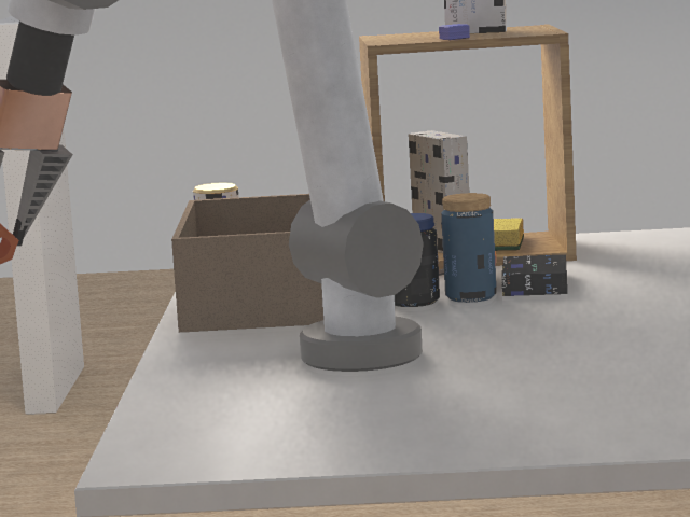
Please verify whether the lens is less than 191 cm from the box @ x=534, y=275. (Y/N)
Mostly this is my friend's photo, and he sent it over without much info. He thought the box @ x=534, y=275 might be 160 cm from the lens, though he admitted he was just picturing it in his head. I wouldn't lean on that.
N
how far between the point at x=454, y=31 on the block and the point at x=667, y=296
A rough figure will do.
Looks like 49 cm.
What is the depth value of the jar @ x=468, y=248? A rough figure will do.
About 260 cm.
